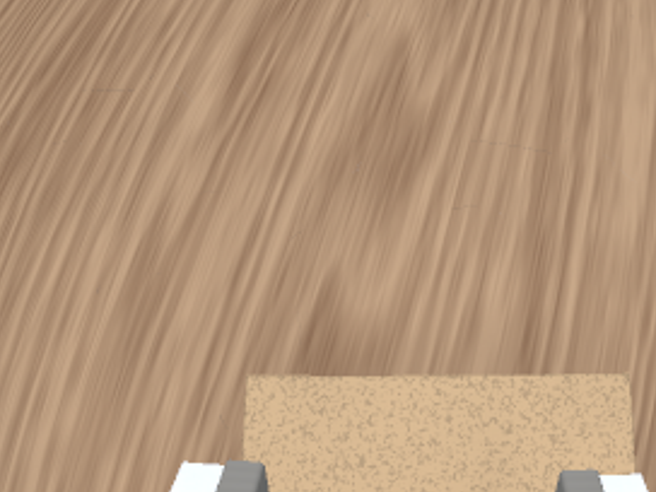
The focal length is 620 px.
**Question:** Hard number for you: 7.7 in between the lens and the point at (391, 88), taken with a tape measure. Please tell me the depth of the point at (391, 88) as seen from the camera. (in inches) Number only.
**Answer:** 7.7

